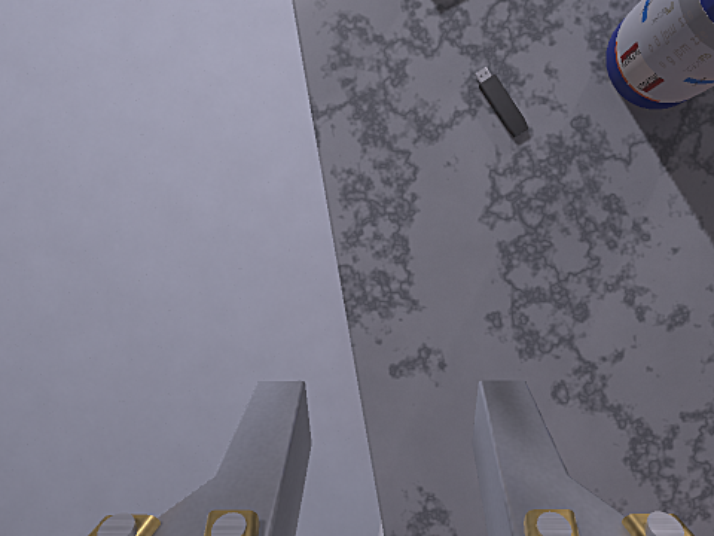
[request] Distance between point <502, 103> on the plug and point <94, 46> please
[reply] 122.8 cm
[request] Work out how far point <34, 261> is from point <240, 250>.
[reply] 49.4 cm
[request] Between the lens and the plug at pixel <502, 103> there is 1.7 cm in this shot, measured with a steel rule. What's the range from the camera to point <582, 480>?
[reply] 31.6 cm
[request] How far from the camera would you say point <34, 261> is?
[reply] 127.1 cm
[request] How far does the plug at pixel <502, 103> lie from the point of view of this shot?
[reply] I think there's been a mix-up: it looks like 30.6 cm, not 1.7 cm.
